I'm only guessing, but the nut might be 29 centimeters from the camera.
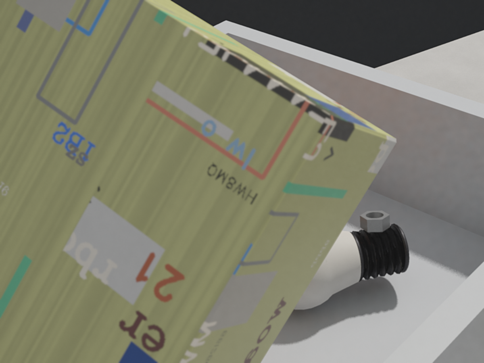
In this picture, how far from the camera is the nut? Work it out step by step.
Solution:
Real span ≈ 1.5 cm
Endpoints: (360, 221), (389, 221)
Apparent span = 389 - 360 = 29 px
Focal length ≈ 920 px
Distance = focal length · real span / apparent span = 920 · 1.5 / 29 = 47.6 cm
